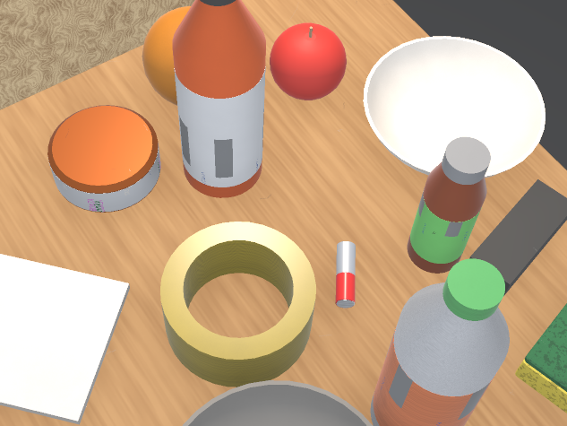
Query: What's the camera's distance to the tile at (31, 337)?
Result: ~63.7 centimeters.
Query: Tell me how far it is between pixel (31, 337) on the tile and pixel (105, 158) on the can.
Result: ~14.6 centimeters.
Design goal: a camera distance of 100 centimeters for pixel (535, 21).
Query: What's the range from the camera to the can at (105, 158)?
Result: ~68.9 centimeters.
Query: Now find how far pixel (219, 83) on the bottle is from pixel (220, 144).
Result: ~6.7 centimeters.
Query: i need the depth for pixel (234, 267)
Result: ~67.2 centimeters.
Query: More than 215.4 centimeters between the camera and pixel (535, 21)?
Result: No.
